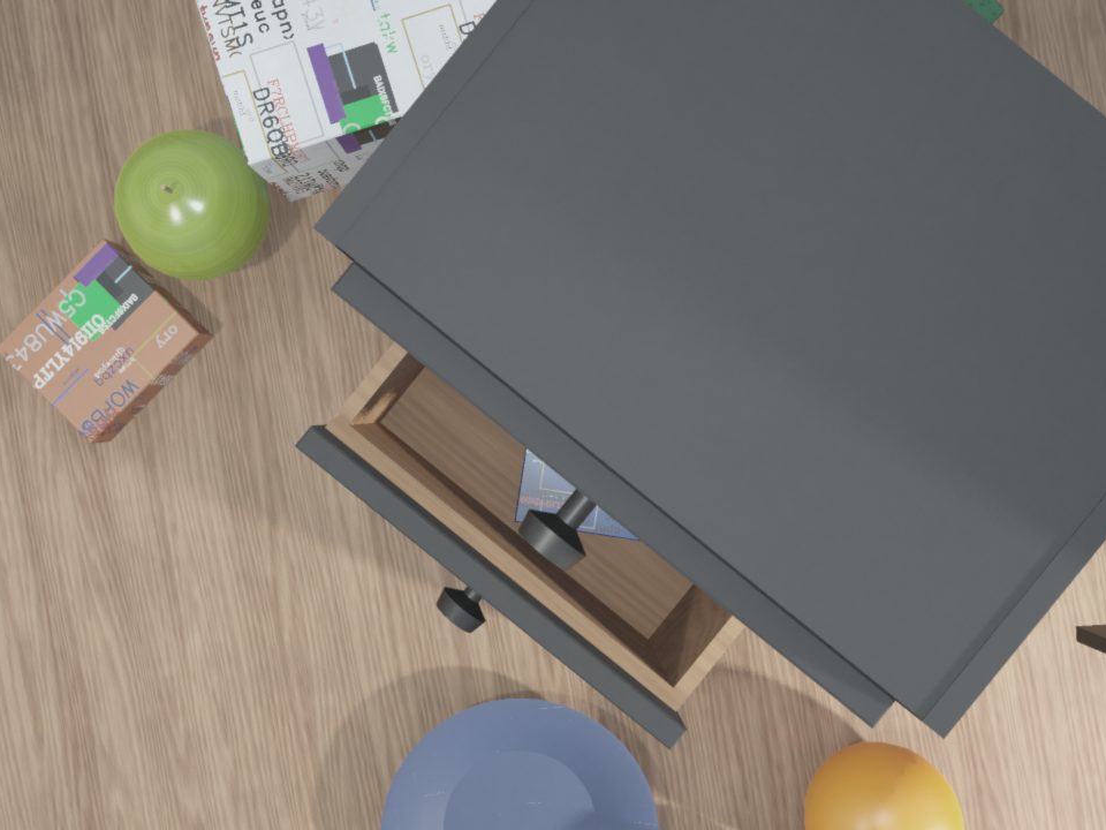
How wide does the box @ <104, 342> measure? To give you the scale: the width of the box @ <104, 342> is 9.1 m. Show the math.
9.1 m can't be right, so I'll go by the picture.
Depth ≈ 56.4 cm
Endpoints: (46, 399), (161, 284)
Size in pixels = √((161 − 46)² + (399 − 284)²) = 163 px
Focal length ≈ 1010 px
Physical size = depth × size in pixels ÷ focal length = 56.4 × 163 ÷ 1010 = 9.1 cm
